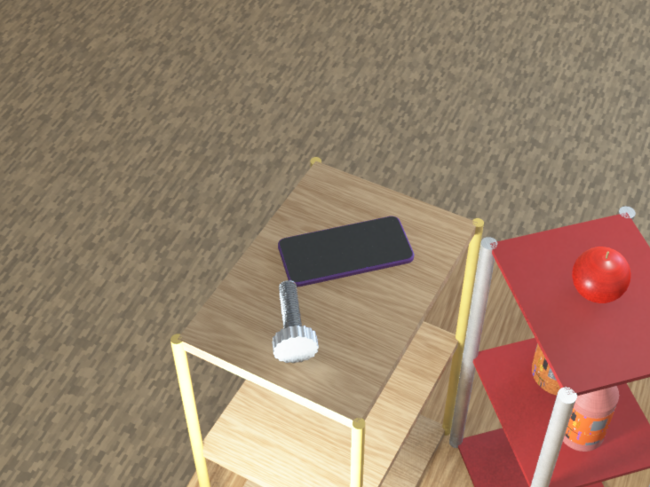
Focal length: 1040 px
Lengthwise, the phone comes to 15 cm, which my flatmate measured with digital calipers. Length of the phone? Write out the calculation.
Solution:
Actual size ≈ 15.0 cm (your figure)
So the length is 15.0 cm.
